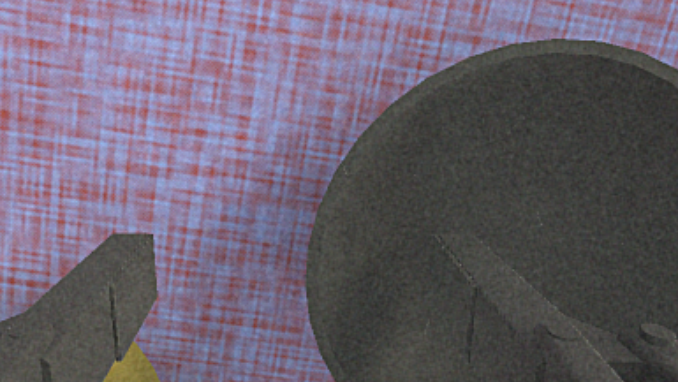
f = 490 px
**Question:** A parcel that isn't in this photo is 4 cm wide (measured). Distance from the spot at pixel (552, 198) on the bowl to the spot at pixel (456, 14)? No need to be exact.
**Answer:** 6 cm

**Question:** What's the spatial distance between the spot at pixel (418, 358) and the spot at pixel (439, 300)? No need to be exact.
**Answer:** 3 cm

